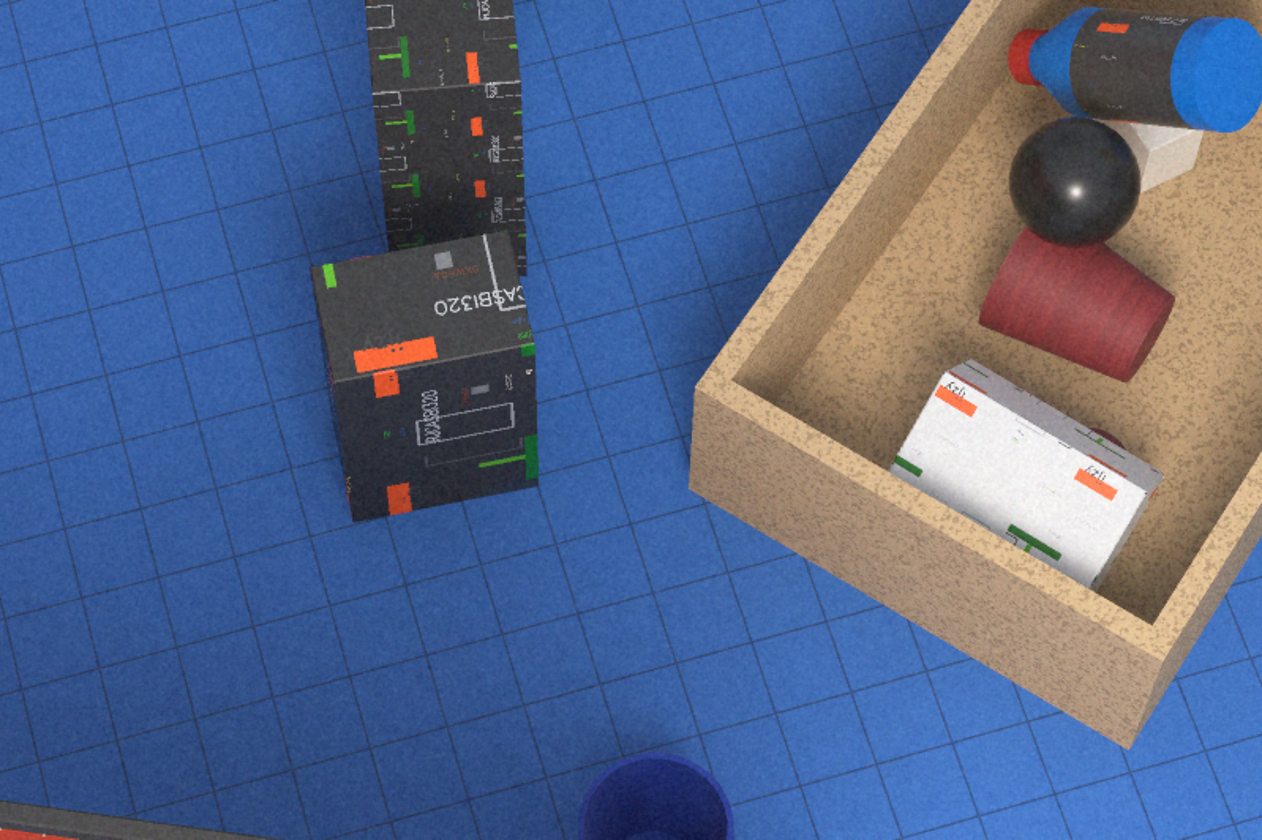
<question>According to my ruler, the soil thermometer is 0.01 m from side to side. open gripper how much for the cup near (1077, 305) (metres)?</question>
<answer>approximately 0.09 m</answer>
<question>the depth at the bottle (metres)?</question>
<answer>approximately 1.82 m</answer>
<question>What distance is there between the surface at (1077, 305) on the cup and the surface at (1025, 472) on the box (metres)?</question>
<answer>approximately 0.12 m</answer>
